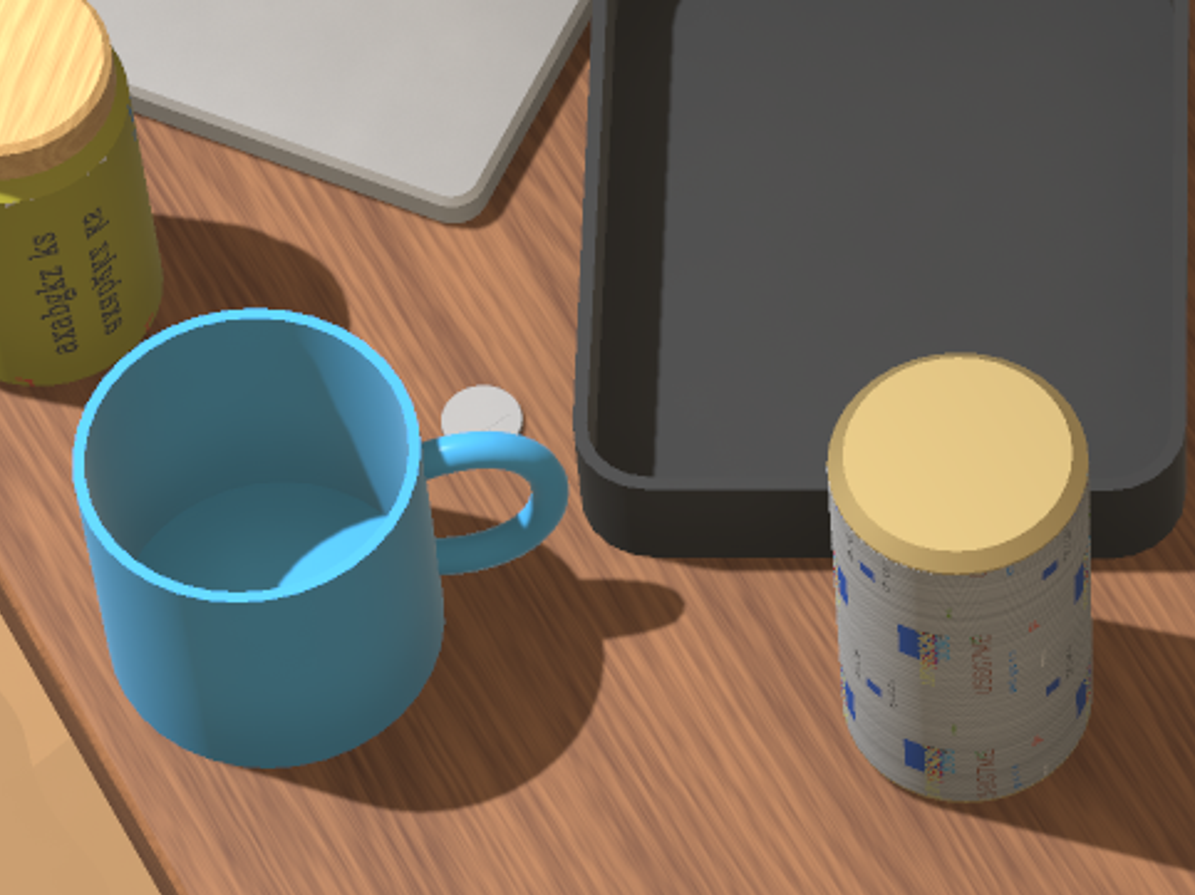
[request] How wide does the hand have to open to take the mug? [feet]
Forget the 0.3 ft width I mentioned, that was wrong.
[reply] 0.4 ft
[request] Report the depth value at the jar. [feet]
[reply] 7.3 ft
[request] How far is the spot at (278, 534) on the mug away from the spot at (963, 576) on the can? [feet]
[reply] 0.8 ft
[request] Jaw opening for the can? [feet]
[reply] 0.2 ft
